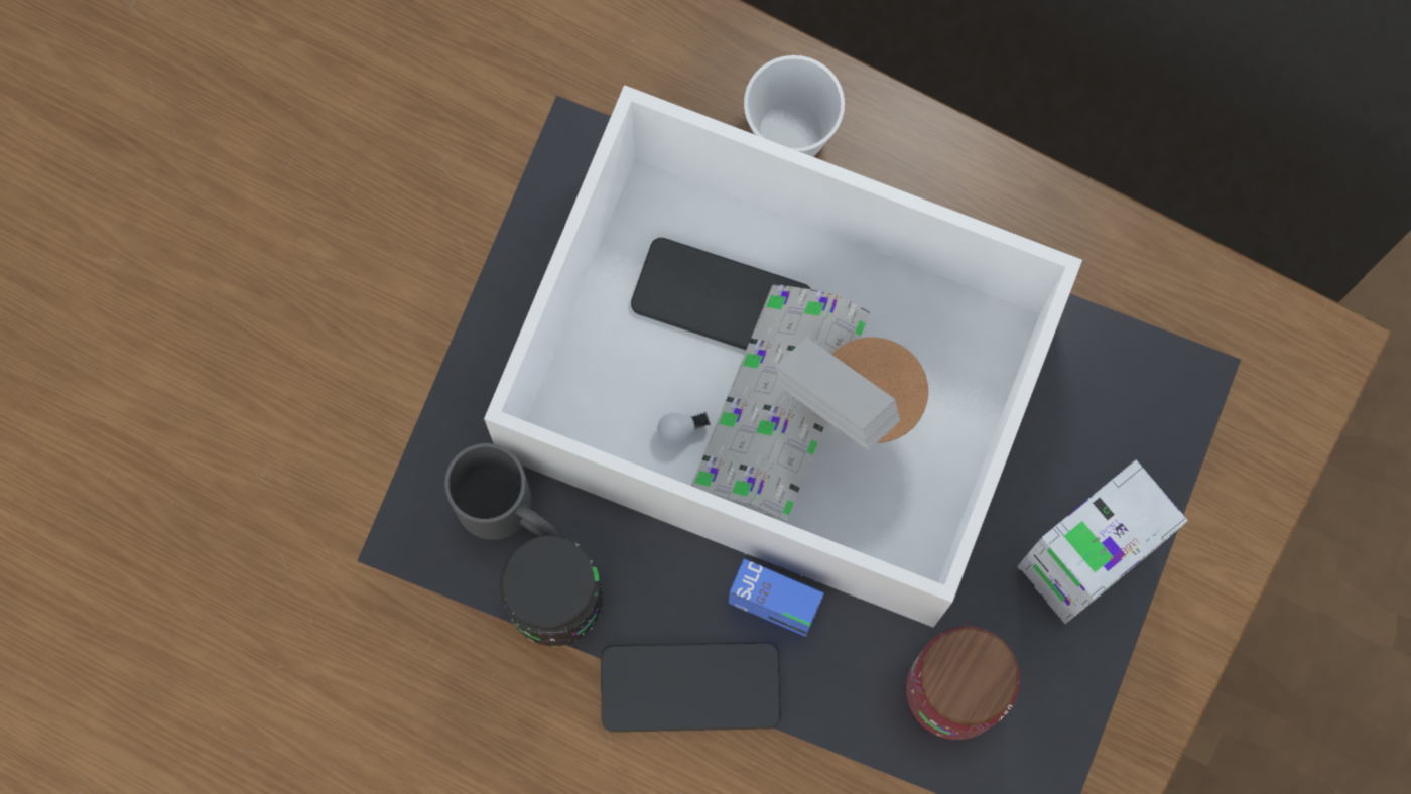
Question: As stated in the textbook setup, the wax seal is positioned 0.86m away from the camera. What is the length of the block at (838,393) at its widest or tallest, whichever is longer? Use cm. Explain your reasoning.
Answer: Distance ≈ 222.8 cm
Edge pixels: (786, 356), (889, 430)
Size in pixels = sqrt((889 - 786)^2 + (430 - 356)^2) = 127 px
Focal length ≈ 2750 px
Physical size = distance * size in pixels / focal length = 222.8 * 127 / 2750 = 10.3 cm
